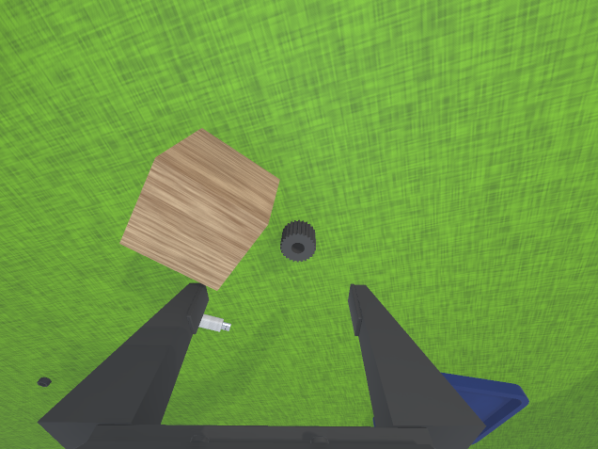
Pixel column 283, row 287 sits 0.199 meters from the camera.
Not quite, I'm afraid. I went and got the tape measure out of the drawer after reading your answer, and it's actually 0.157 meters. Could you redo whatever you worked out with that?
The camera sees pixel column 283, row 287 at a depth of 0.157 meters.
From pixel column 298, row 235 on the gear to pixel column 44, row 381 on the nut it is 0.264 meters.
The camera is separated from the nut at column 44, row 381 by 0.221 meters.
